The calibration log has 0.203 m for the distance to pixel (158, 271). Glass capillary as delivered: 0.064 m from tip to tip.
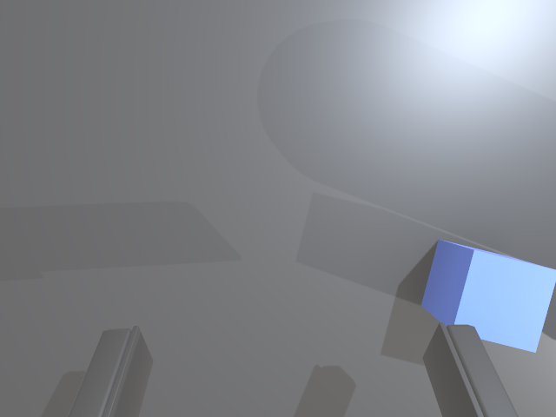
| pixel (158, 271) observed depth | 0.203 m. |
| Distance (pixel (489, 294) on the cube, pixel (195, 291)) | 0.147 m. |
